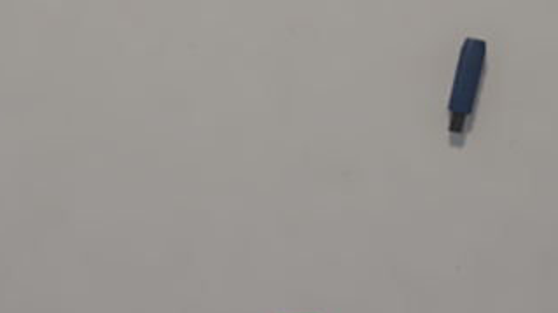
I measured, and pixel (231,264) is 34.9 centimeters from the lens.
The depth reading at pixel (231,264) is 34.9 centimeters.
